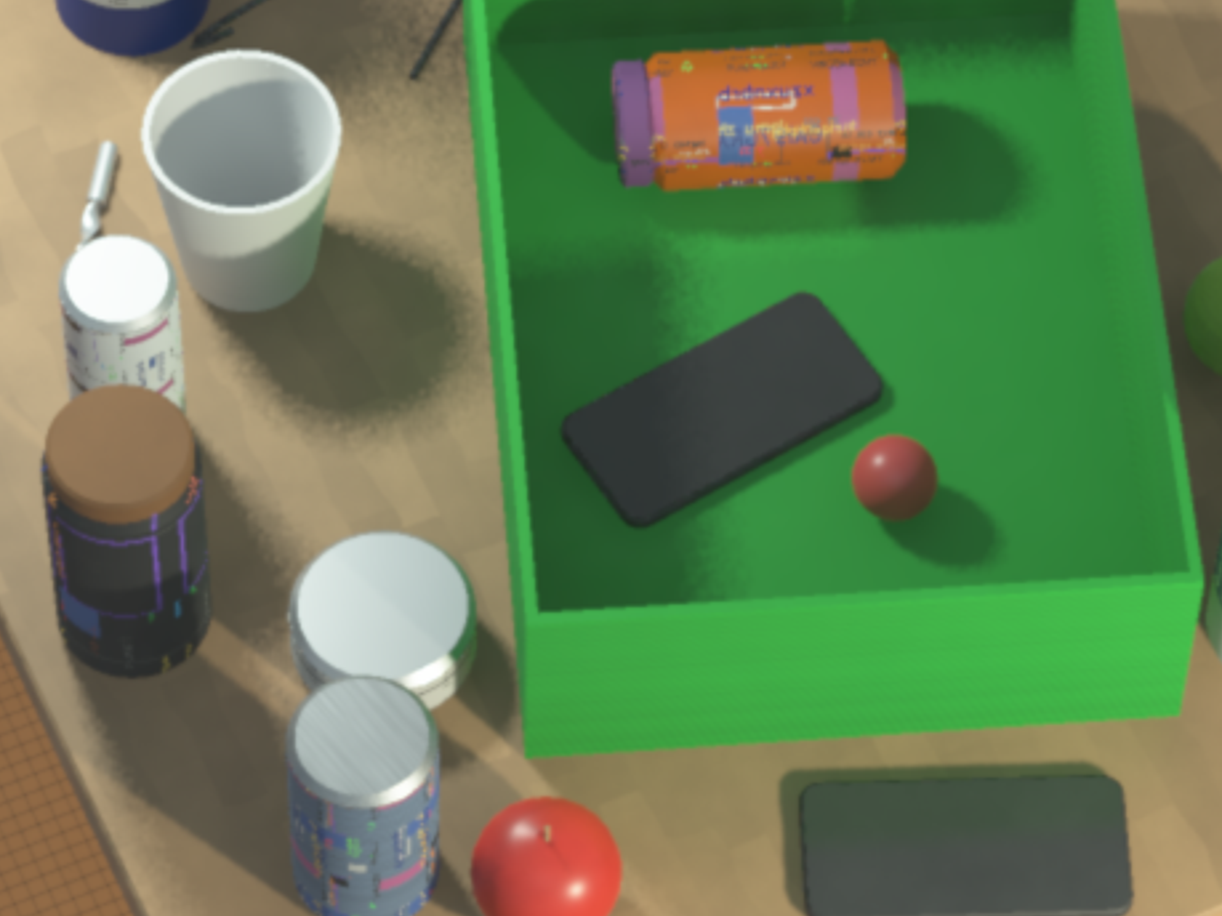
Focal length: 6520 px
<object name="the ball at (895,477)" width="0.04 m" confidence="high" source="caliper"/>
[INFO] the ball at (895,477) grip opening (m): 0.04
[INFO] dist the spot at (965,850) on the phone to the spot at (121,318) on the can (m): 0.46
